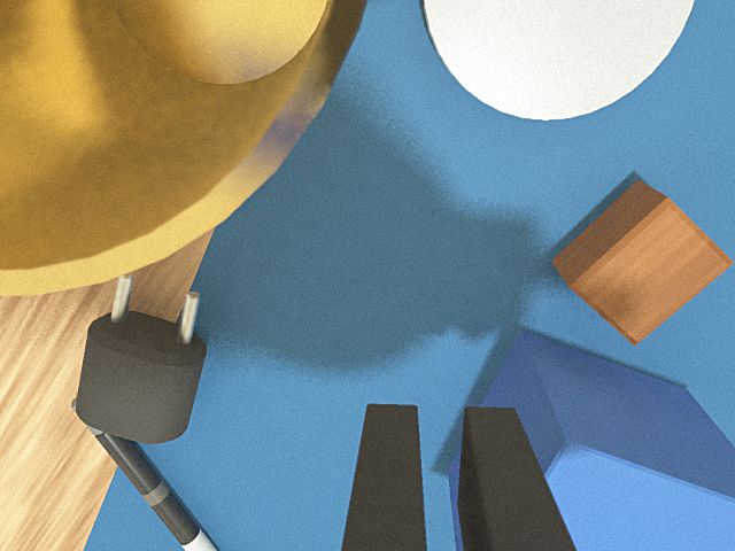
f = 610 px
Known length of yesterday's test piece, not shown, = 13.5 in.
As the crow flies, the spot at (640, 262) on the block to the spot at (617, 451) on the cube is 1.8 in.
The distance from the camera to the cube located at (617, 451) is 5.2 in.
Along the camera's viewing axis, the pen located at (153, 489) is 7.9 in out.
